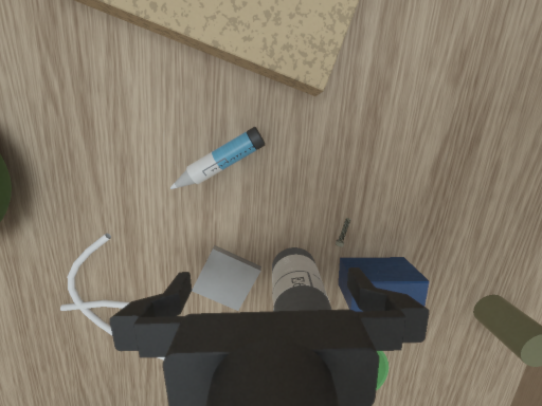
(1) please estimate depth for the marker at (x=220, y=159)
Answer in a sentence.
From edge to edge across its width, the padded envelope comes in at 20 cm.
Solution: It's about 22 cm away.
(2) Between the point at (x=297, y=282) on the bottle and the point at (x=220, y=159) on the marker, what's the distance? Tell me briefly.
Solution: Straight line: 11 cm.
